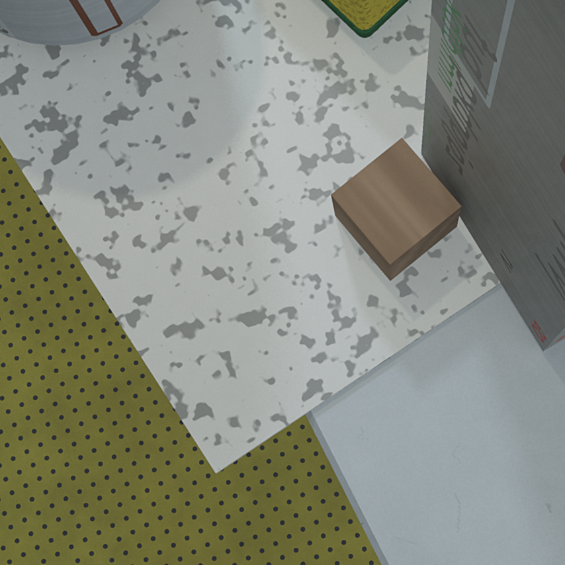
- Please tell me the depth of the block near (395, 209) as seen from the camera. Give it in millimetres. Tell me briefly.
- 368 mm, roughly.
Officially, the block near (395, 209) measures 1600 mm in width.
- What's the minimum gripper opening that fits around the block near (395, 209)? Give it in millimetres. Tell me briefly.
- Roughly 30 mm. The 1600 mm figure must have the wrong number or unit.
